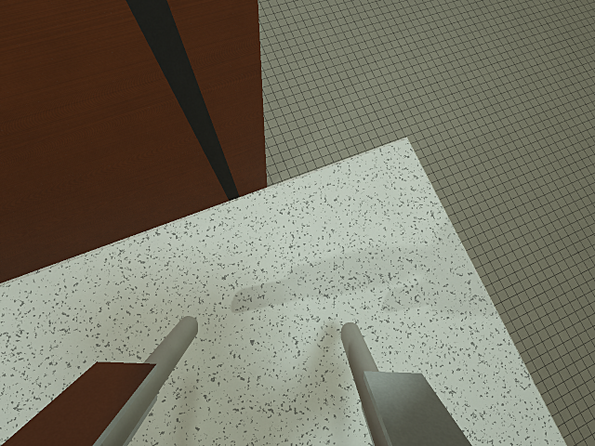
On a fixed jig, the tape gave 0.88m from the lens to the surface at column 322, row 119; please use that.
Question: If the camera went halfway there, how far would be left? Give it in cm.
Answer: That would be 44 cm.

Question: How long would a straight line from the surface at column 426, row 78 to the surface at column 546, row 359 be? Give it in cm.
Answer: Straight line: 91.5 cm.

